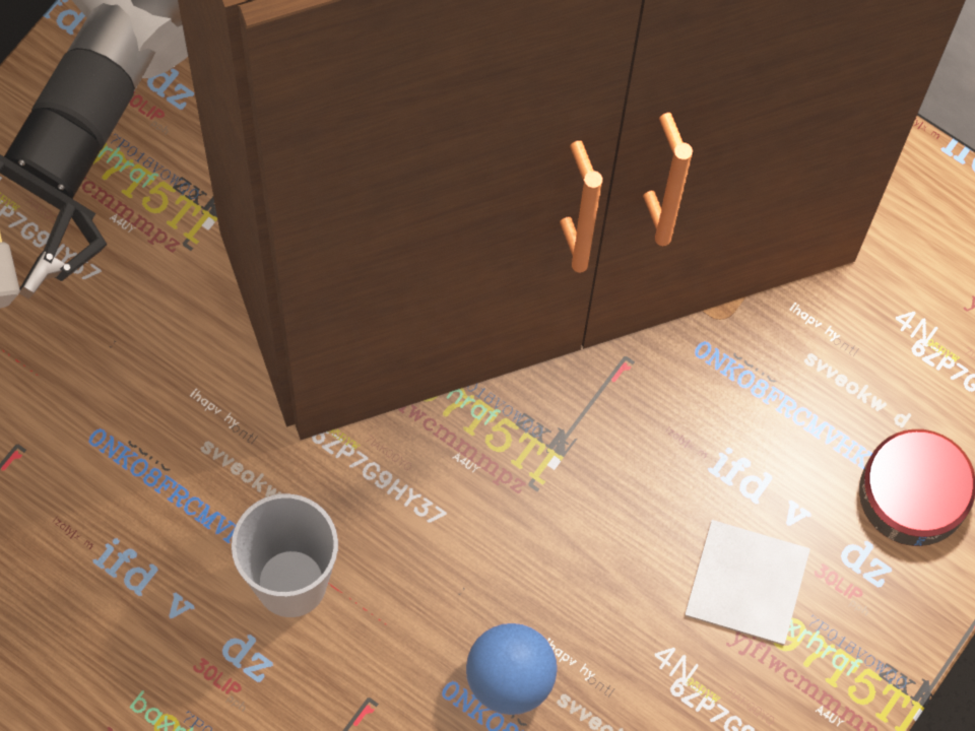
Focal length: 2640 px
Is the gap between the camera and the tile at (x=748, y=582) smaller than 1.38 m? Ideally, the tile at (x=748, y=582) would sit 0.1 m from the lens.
No
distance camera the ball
Measured from the camera, the ball is 1.9 m away.
